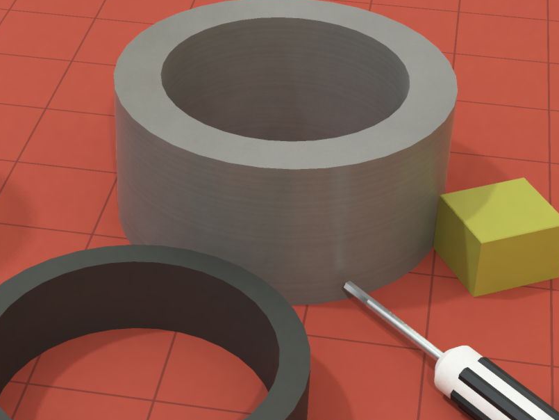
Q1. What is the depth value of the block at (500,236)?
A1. 420 mm

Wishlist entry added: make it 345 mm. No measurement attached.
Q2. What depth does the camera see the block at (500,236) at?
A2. 420 mm

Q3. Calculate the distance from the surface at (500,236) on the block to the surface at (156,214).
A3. 101 mm

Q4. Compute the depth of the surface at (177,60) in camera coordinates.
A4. 454 mm

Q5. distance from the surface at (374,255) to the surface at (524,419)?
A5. 76 mm

